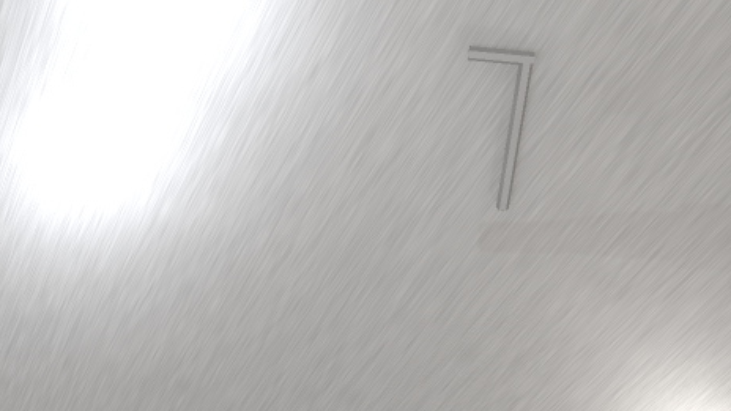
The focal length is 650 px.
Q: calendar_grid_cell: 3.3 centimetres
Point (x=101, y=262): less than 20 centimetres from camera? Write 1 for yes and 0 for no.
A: 0
